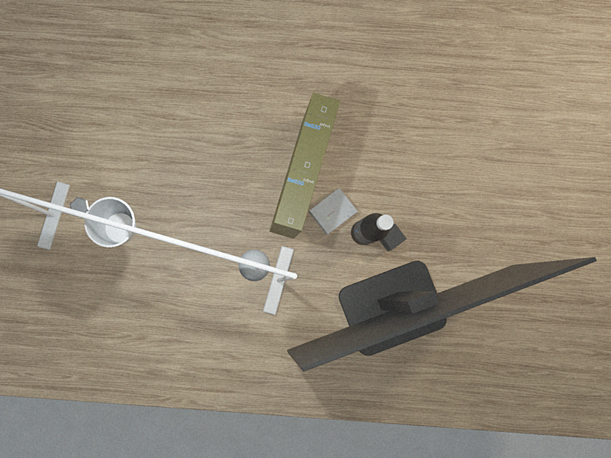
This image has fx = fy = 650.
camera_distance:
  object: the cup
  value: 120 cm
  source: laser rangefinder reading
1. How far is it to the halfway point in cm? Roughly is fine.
60 cm
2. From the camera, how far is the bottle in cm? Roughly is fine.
133 cm
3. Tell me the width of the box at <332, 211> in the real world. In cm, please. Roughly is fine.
9 cm
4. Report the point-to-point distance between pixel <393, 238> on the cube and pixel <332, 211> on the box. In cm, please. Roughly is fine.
15 cm
